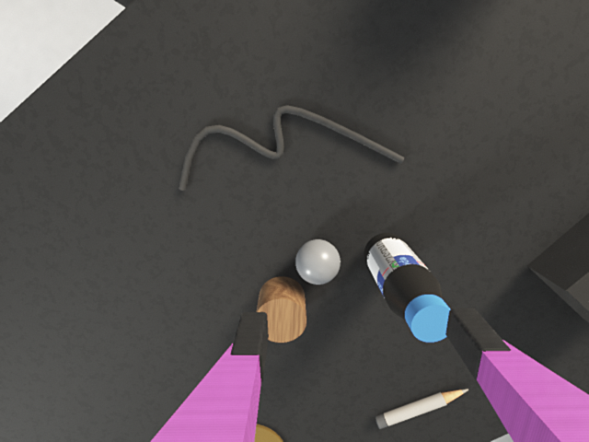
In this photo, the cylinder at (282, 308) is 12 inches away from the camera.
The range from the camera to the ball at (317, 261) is 11.5 inches.
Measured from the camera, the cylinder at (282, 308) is 12 inches away.
